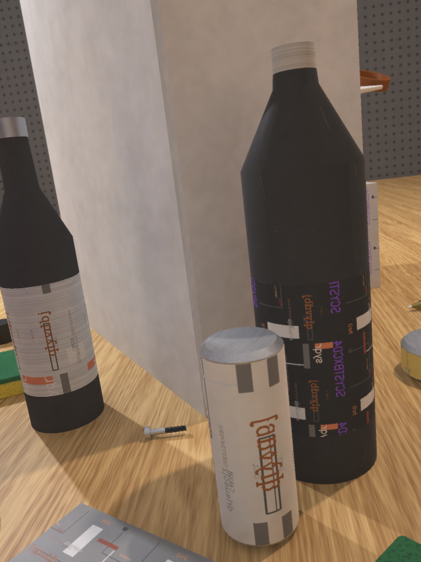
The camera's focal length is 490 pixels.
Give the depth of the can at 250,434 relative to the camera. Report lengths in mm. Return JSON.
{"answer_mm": 293}
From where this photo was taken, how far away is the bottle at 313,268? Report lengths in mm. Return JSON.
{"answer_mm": 328}
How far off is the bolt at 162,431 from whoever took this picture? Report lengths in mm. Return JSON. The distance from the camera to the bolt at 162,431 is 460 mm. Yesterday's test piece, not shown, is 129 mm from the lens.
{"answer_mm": 460}
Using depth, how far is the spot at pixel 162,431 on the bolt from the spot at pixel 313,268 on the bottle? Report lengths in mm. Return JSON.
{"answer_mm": 227}
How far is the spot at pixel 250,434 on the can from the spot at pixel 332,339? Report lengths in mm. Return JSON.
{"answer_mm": 93}
